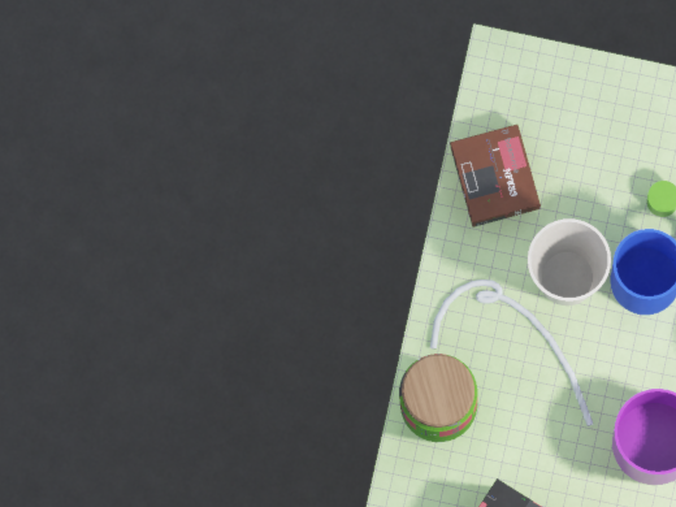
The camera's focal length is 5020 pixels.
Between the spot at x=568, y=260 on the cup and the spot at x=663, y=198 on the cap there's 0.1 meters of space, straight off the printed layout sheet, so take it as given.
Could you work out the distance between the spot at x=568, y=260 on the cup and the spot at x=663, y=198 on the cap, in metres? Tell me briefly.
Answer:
It's 0.1 meters.
